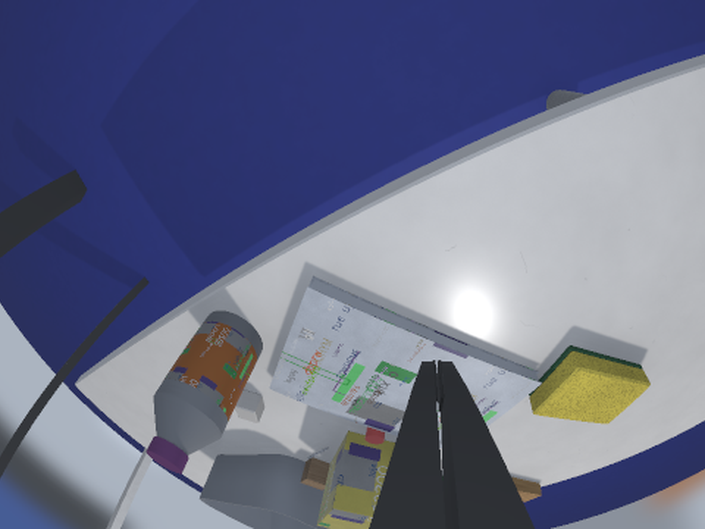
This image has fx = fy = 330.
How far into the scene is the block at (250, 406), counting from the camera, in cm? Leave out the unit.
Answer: 32.7
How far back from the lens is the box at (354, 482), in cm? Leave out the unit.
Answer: 29.8
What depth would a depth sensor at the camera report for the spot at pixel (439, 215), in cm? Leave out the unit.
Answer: 19.7
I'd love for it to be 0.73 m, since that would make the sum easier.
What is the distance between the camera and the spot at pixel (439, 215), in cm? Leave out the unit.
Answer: 19.7
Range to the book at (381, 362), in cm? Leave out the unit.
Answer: 25.5
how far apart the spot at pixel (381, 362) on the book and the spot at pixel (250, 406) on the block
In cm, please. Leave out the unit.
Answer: 16.9
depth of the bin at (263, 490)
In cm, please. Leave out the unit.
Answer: 38.2
